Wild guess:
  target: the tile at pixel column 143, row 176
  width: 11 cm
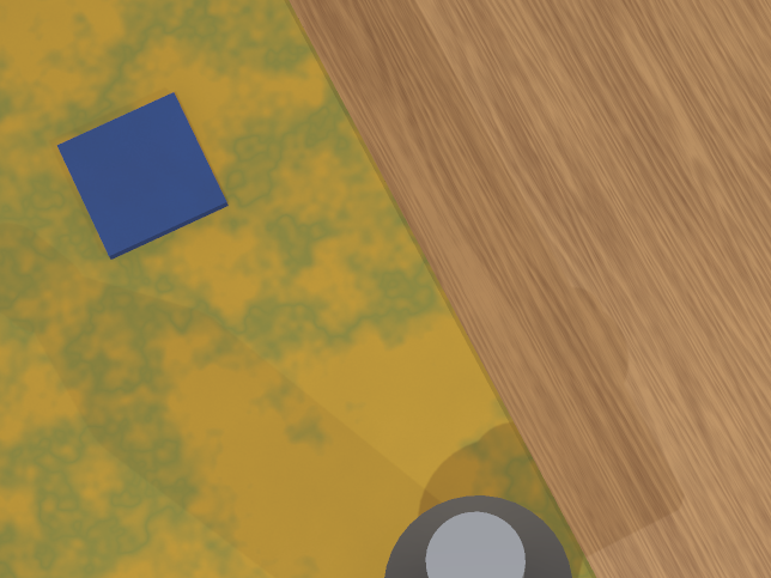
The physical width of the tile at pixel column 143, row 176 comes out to 5.3 cm.
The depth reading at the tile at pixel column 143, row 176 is 78.6 cm.
